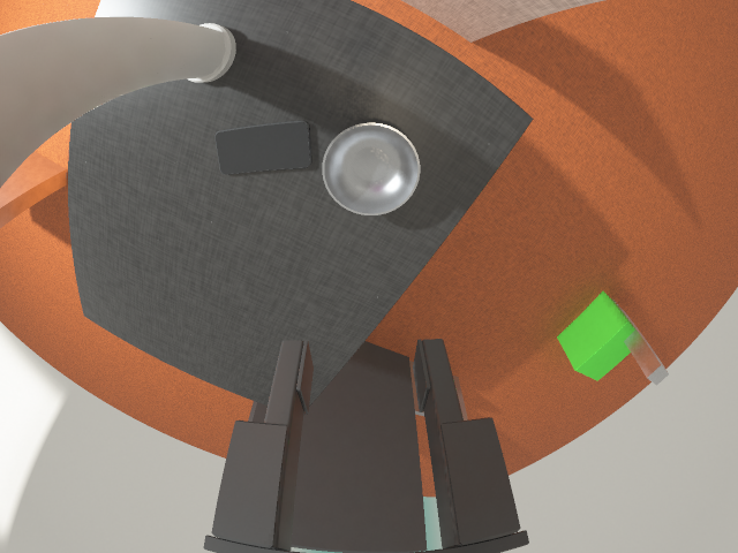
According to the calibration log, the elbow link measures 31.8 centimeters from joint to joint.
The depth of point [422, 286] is 160.4 centimeters.
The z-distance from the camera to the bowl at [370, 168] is 40.9 centimeters.
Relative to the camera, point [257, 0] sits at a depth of 26.1 centimeters.
